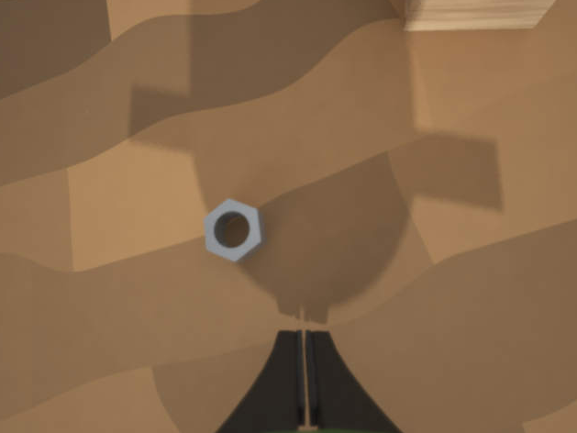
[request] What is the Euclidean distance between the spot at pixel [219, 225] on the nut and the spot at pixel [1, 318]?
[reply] 9.8 cm
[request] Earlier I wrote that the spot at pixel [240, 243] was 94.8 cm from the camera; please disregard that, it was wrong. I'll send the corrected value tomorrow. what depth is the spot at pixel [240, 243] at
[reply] 11.7 cm
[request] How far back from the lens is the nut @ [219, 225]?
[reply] 11.3 cm
